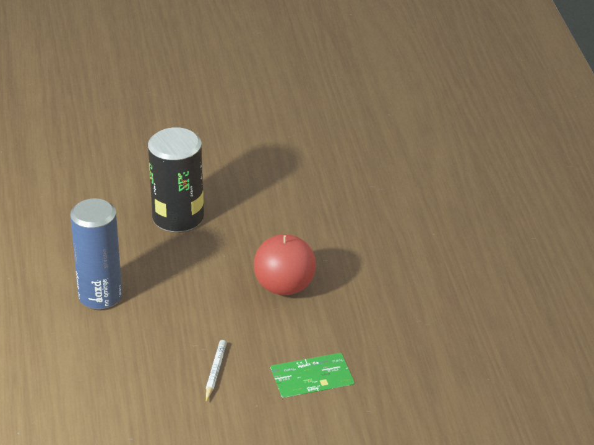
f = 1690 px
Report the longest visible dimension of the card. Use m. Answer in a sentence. The true length of the card, not its pixel size, is 0.09 meters.
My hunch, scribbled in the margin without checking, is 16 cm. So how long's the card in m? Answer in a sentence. The overall length of the card works out to 0.09 meters.
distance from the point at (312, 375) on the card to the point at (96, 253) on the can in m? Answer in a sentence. Between the point at (312, 375) on the card and the point at (96, 253) on the can, the distance is 0.29 meters.
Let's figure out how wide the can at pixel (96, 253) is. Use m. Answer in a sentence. The width across the can at pixel (96, 253) works out to 0.05 meters.
